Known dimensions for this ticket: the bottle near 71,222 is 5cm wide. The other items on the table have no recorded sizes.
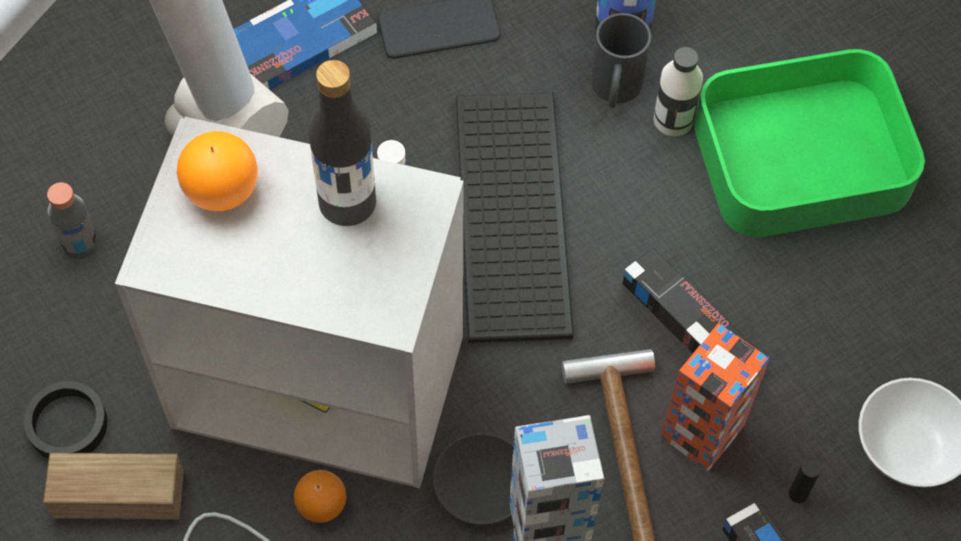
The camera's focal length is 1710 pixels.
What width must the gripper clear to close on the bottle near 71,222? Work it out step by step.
Physical size ≈ 5.0 cm, as given
So the width is 5.0 cm.
